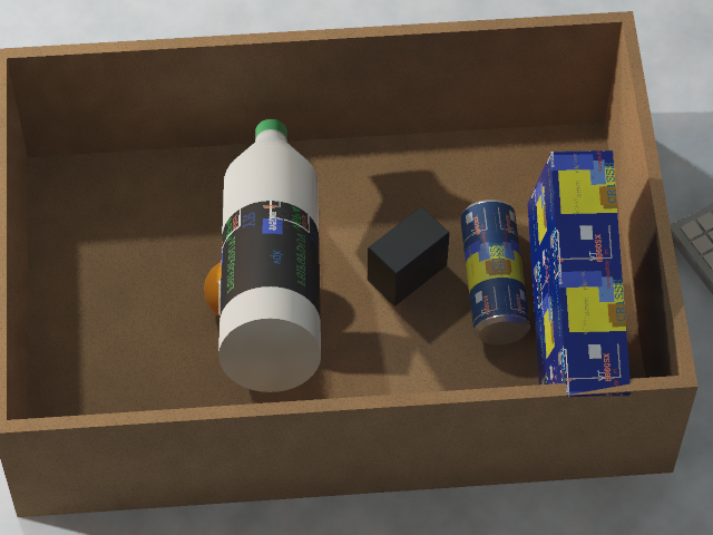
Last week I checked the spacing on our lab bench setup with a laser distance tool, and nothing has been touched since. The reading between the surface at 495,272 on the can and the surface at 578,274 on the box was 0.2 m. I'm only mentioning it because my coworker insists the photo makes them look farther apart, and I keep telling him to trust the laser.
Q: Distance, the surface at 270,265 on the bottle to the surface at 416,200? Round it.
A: 0.3 m
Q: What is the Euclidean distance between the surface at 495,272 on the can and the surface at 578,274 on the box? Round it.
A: 0.2 m
